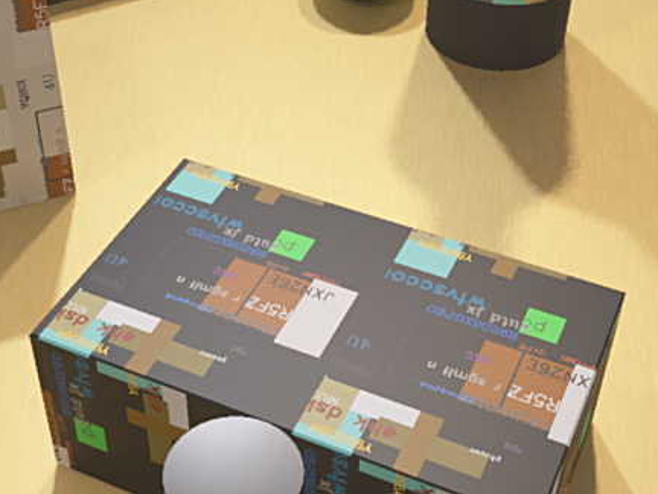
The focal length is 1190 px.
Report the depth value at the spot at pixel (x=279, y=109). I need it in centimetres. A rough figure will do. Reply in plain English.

The camera sees the spot at pixel (x=279, y=109) at a depth of 59 cm.

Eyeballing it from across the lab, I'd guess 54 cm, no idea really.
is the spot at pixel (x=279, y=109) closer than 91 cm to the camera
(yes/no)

Yes.

